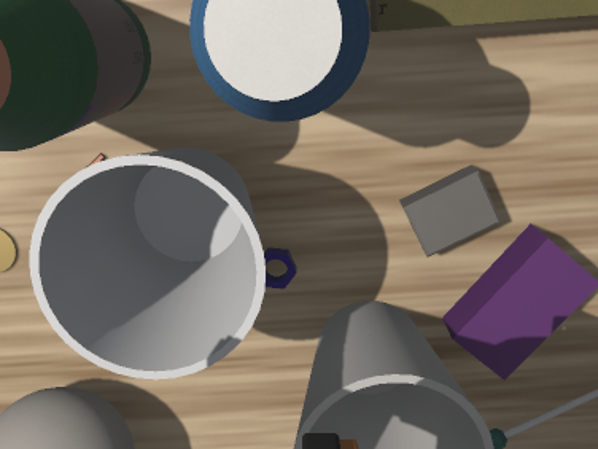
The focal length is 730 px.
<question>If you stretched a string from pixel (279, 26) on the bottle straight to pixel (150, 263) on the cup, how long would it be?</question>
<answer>Roughly 0.173 meters in a straight line.</answer>
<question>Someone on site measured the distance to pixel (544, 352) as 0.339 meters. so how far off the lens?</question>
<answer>Depth: 0.339 meters.</answer>
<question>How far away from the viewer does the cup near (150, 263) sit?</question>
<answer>0.311 meters from the camera.</answer>
